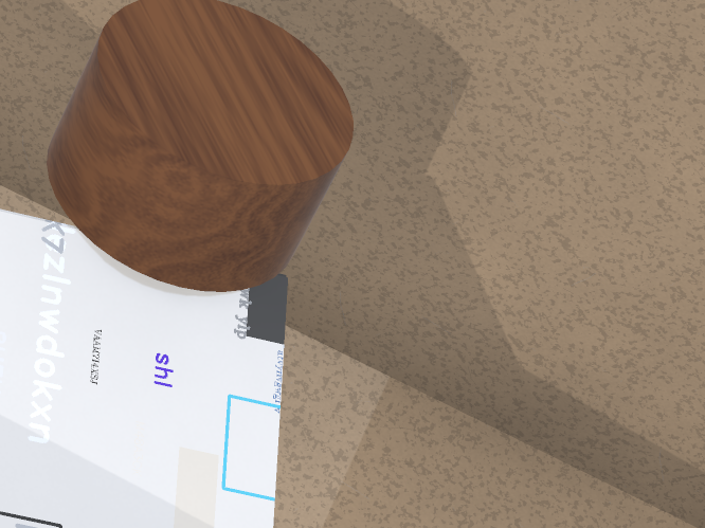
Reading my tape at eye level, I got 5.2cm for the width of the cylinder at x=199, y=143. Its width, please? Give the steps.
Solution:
Real size ≈ 5.2 cm (from the question)
Answer: 5.2 cm
